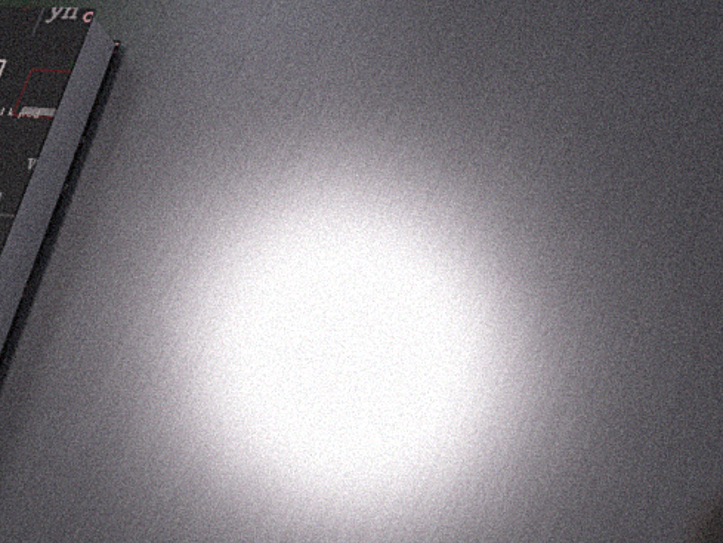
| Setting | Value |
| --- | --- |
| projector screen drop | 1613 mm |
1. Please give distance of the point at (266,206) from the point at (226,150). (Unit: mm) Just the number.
30
